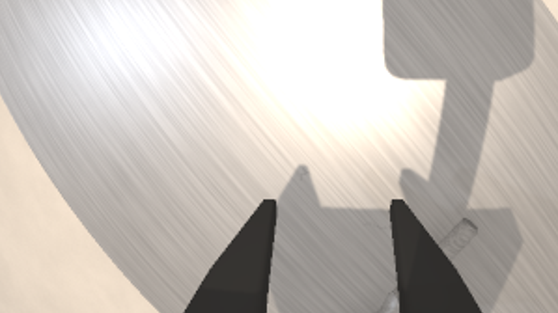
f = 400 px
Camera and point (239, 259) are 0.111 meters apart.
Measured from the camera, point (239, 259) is 0.111 meters away.
